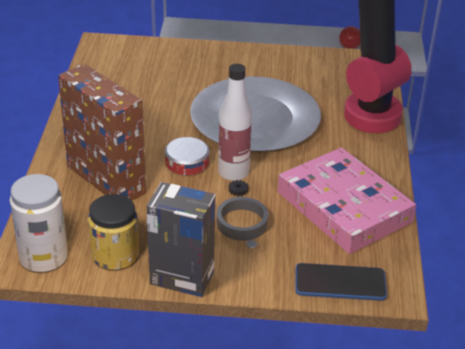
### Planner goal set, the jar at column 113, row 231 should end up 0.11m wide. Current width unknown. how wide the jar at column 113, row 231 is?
0.08m

